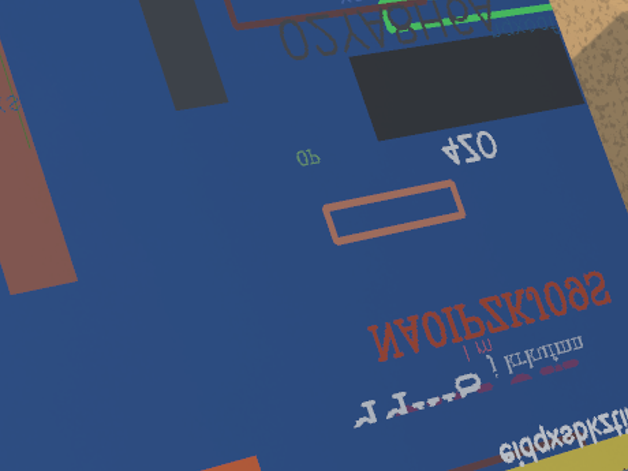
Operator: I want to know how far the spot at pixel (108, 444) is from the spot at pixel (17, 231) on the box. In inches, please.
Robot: 1.5 in
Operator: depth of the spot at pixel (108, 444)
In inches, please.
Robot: 14 in
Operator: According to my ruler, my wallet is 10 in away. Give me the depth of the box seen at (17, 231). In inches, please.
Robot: 14.1 in
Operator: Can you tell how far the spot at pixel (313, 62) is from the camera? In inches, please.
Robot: 16 in
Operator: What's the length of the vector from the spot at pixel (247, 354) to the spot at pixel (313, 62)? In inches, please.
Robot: 2.4 in
